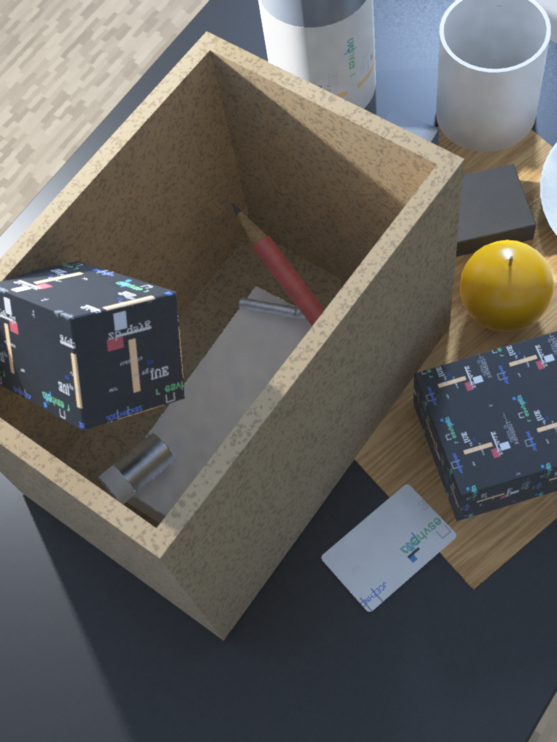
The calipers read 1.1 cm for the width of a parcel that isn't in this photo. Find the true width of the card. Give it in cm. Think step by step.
Distance ~ 76.7 cm
Opposite edges: (365, 519), (412, 574)
Span in the image = sqrt((412 - 365)**2 + (574 - 519)**2) = 72 px
Focal length ~ 1050 px
Actual span = distance * span in the image / focal length = 76.7 * 72 / 1050 = 5.3 cm
